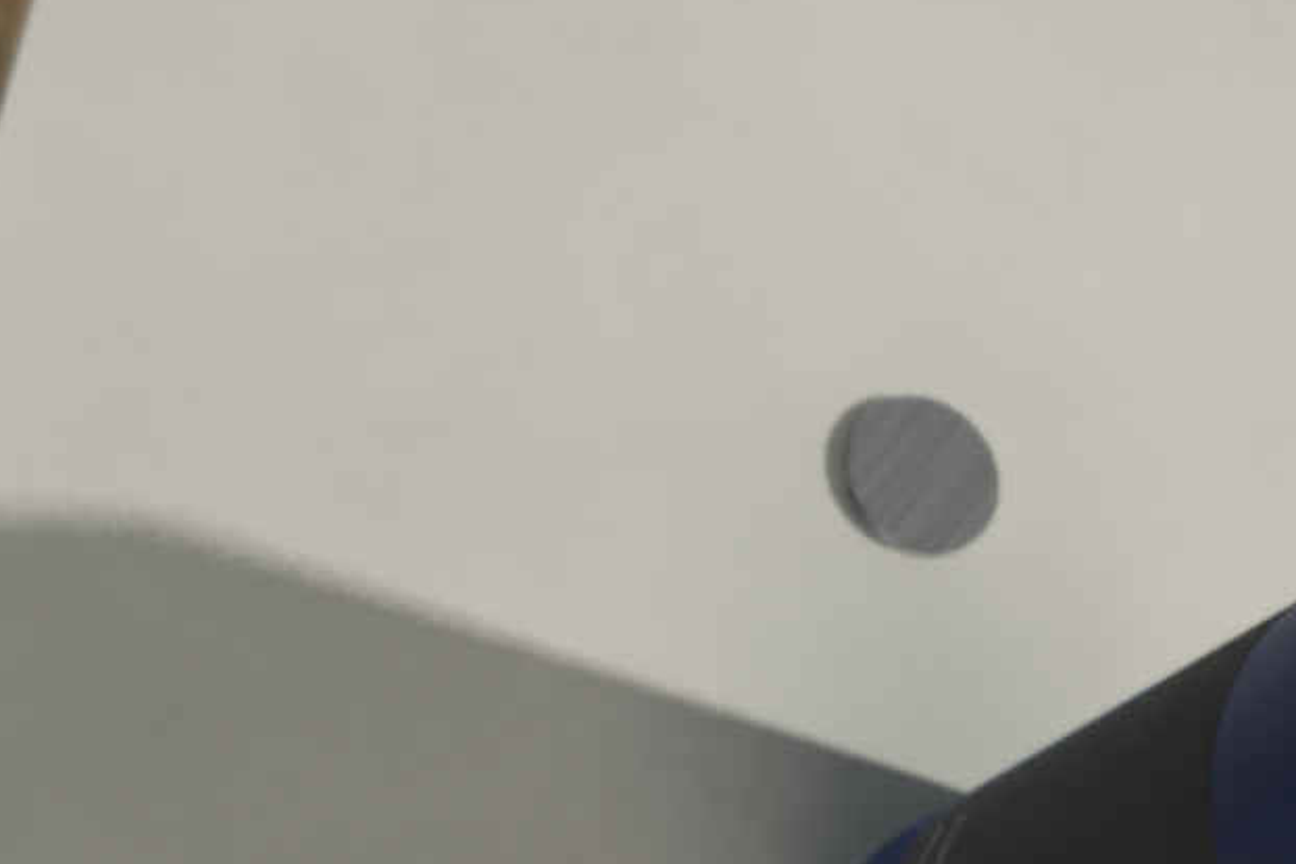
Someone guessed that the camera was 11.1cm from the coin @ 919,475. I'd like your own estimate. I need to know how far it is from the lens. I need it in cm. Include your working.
Actual size ~ 1.8 cm
Edges: (861, 417), (980, 536)
Size in pixels = sqrt((980 - 861)**2 + (536 - 417)**2) = 168 px
Focal length ~ 2380 px
Distance = focal length * actual size / size in pixels = 2380 * 1.8 / 168 = 25.5 cm
